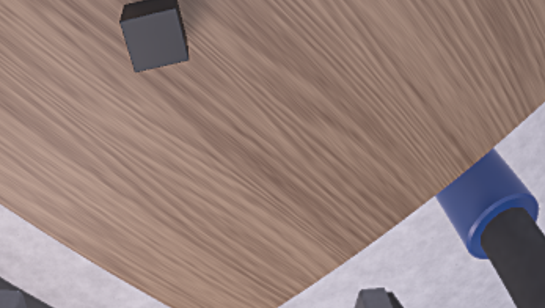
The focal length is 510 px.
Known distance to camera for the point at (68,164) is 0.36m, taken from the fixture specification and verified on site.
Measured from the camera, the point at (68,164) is 0.36m away.
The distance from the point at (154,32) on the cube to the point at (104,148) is 0.115m.
